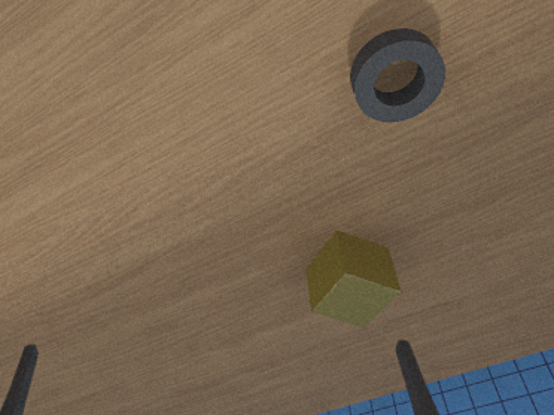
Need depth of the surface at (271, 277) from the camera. Estimated at 0.509m.
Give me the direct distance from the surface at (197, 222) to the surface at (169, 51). 0.152m
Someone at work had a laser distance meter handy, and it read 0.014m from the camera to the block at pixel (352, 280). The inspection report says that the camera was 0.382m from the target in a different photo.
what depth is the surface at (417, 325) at Roughly 0.567m.
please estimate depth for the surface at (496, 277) Maybe 0.526m.
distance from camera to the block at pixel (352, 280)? About 0.439m, going by the photo. Is 0.014m a typo?
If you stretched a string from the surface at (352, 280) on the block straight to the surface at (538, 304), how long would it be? It comes to 0.226m.
